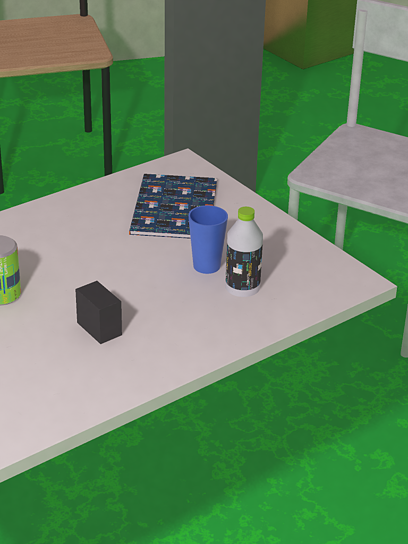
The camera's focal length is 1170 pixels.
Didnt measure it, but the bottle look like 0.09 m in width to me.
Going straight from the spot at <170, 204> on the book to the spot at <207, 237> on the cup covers 0.27 m.
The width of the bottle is 0.06 m.
